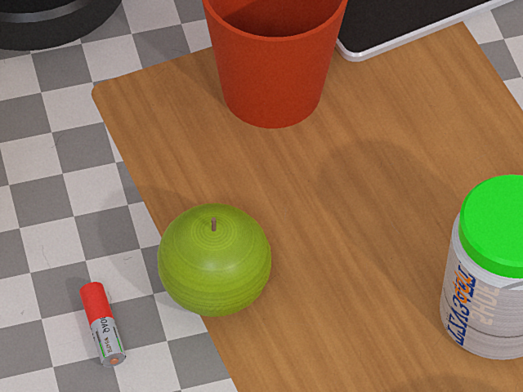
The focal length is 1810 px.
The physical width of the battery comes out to 1.3 cm.
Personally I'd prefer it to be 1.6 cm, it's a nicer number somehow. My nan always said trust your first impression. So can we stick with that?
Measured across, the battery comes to 1.3 cm.
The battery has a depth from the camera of 101.6 cm.
